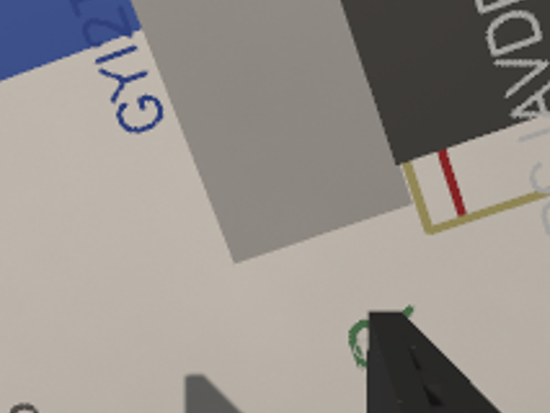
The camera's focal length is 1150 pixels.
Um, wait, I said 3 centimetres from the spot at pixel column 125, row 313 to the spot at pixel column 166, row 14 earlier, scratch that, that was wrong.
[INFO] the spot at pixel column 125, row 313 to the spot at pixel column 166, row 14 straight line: 6 centimetres.
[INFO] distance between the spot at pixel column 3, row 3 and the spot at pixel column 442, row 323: 11 centimetres.
